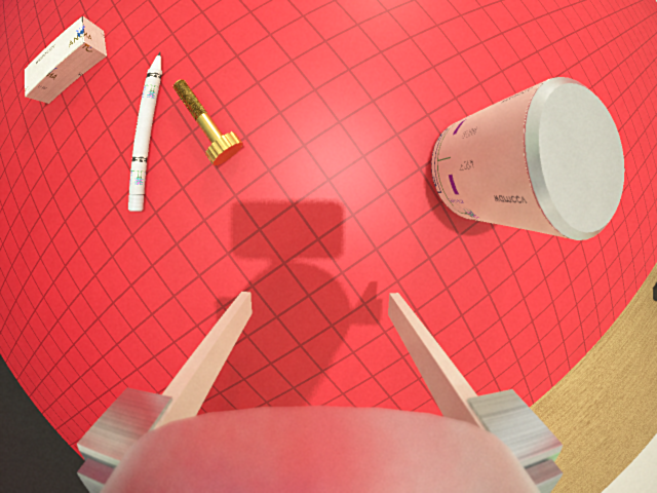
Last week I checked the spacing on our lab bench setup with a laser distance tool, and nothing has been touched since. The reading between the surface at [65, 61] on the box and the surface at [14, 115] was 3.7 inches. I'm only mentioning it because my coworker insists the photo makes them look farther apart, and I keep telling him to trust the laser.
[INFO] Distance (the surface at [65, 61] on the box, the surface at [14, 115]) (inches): 3.7
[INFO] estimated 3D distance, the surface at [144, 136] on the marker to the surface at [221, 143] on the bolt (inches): 2
